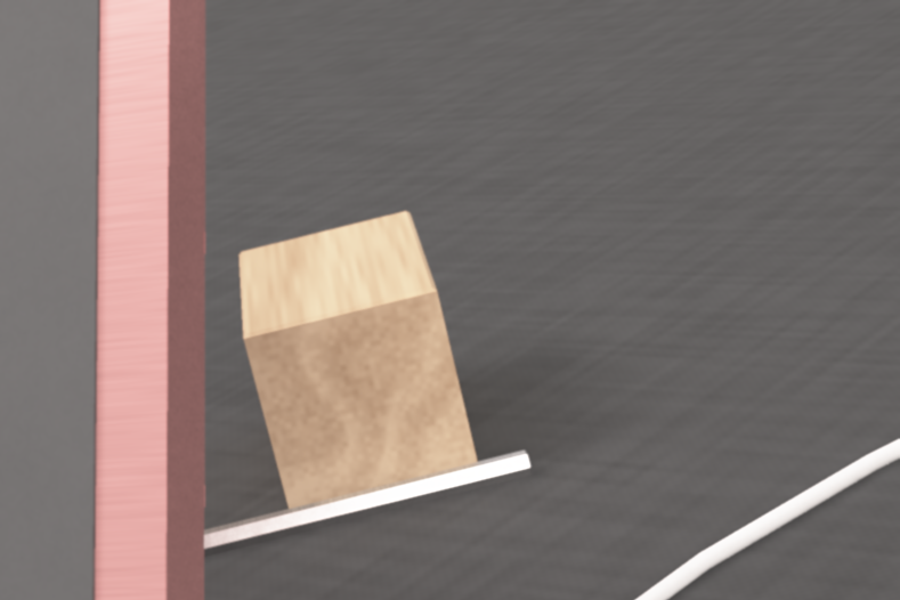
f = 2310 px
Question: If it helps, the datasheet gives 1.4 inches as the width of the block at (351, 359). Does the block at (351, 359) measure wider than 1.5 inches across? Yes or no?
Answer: no

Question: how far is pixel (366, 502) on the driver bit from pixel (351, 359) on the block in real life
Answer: Straight line: 1 inch.

